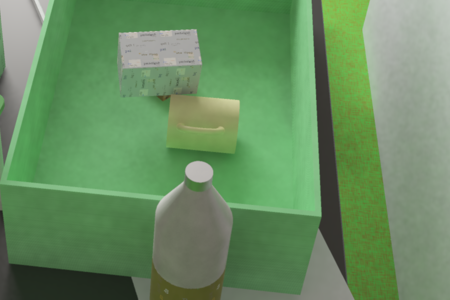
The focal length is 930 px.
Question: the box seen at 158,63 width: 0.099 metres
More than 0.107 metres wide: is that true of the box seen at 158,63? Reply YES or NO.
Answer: NO.

